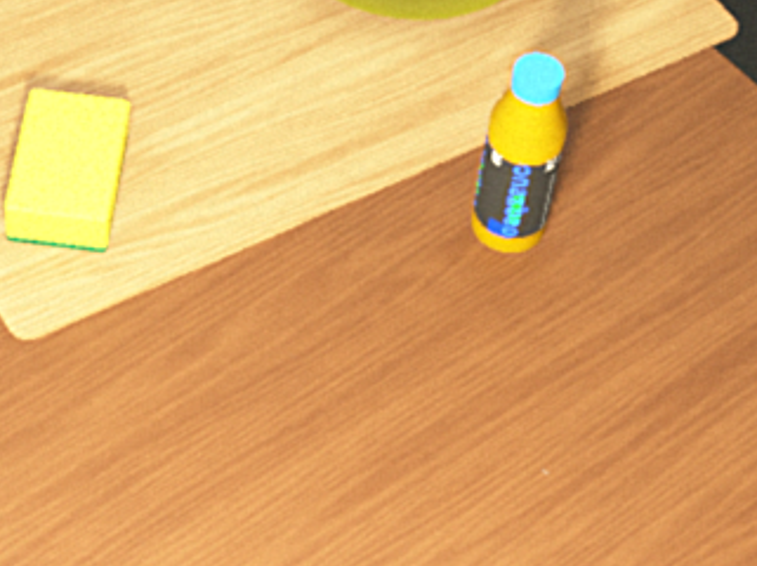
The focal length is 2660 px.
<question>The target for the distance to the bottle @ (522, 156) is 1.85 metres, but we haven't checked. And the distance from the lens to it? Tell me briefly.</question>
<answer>About 1.64 metres from the camera.</answer>
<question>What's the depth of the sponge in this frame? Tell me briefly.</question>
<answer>Roughly 1.71 metres.</answer>
